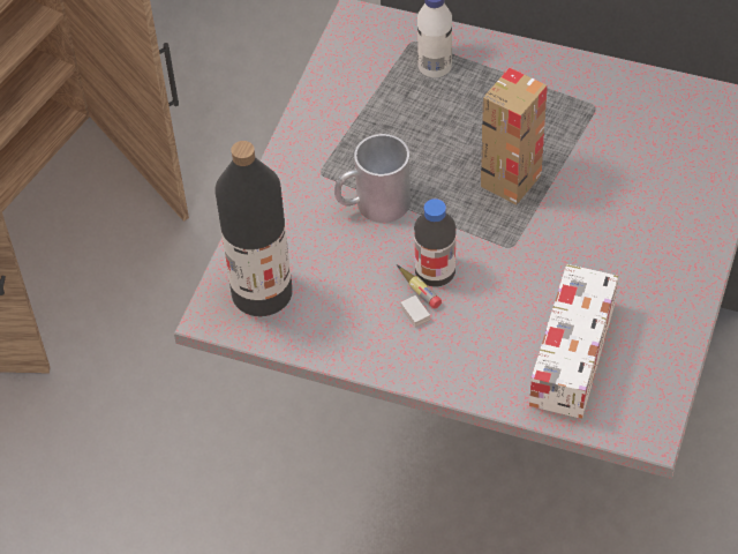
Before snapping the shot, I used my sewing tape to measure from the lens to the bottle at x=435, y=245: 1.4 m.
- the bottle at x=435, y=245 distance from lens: 1.4 m
